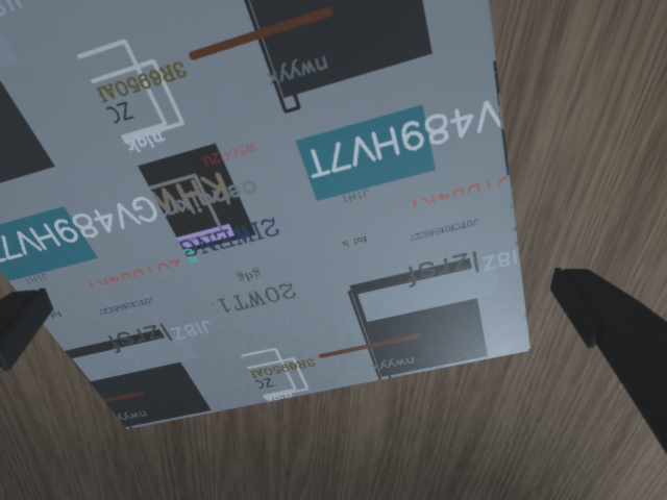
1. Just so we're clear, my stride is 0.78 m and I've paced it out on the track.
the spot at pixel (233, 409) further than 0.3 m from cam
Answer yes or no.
No
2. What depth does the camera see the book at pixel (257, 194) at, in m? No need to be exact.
0.15
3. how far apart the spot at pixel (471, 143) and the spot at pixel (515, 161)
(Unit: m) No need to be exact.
0.04
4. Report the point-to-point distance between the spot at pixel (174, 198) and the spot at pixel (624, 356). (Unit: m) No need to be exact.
0.13
